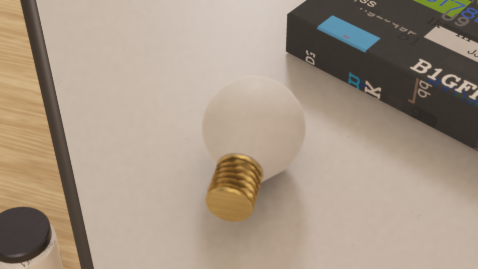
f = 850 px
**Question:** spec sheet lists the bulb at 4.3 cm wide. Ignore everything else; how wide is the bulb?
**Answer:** 4.3 cm

